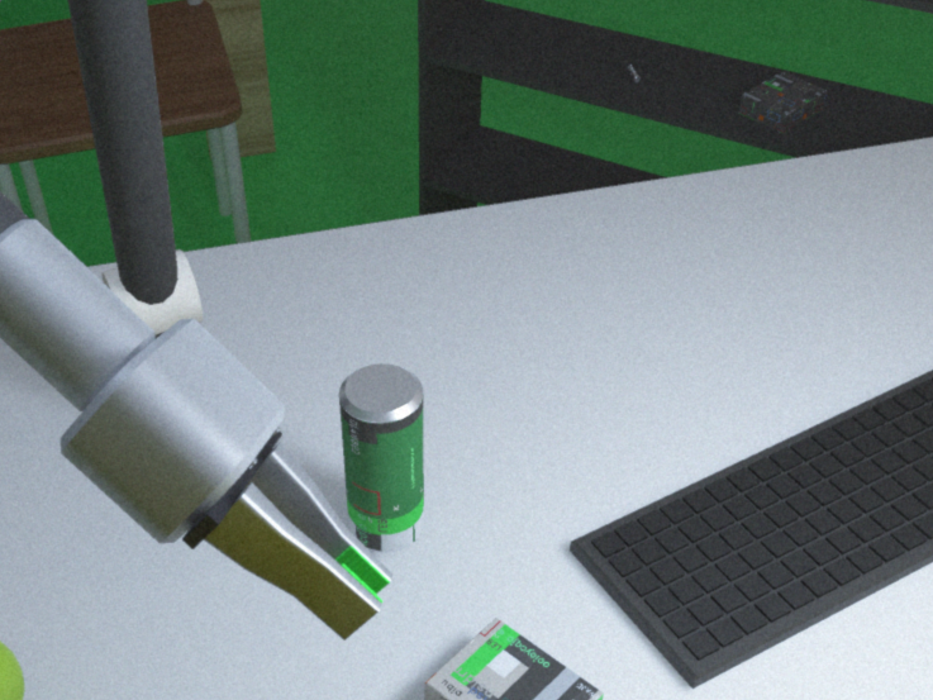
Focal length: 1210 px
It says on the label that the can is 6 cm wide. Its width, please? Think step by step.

Actual span = 6.0 cm (as stated)
Answer: 6.0 cm
